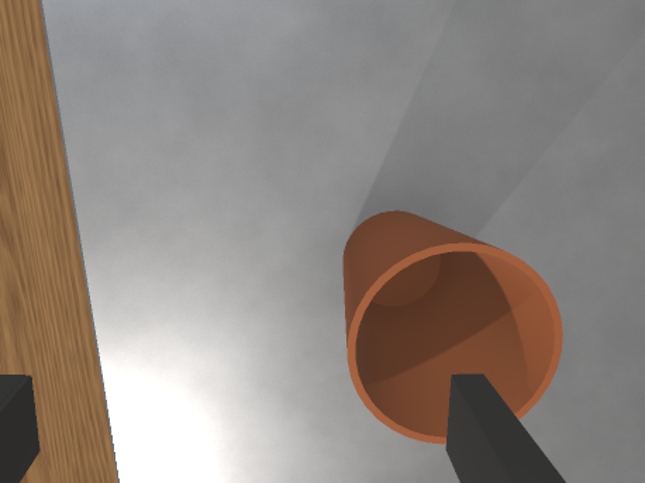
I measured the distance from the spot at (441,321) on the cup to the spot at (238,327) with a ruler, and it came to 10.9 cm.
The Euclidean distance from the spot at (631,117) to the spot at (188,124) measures 22.9 cm.
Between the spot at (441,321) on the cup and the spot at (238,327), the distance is 10.9 cm.
